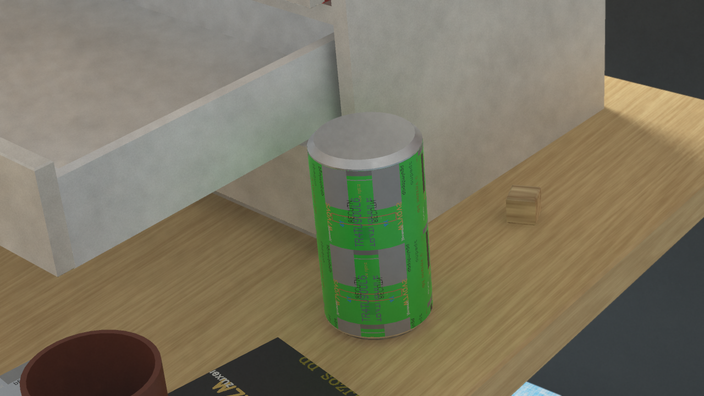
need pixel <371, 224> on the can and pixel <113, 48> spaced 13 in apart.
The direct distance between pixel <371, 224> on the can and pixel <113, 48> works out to 12 in.
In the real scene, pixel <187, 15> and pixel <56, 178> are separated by 13 in, point to point.
